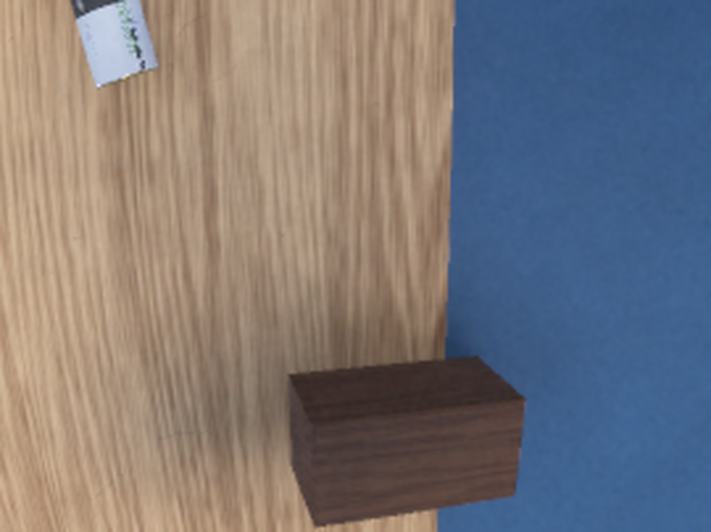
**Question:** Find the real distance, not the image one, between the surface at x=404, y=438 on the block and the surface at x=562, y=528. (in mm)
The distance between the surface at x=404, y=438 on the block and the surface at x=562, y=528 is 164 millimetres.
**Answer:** 164 millimetres

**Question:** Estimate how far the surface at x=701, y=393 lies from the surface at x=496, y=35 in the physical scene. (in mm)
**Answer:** 234 millimetres

